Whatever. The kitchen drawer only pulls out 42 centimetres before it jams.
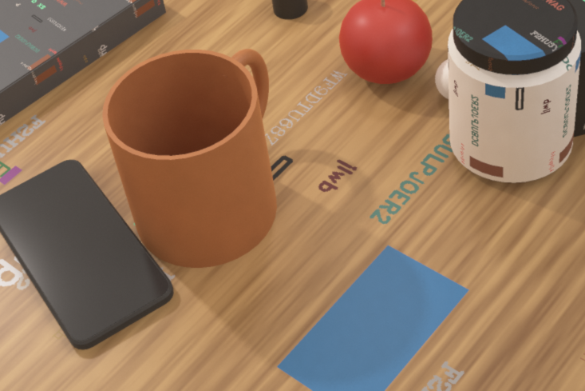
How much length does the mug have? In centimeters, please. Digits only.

13.1

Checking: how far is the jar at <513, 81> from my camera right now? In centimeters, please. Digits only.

64.7

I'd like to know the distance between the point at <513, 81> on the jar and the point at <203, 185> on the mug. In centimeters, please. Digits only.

18.4

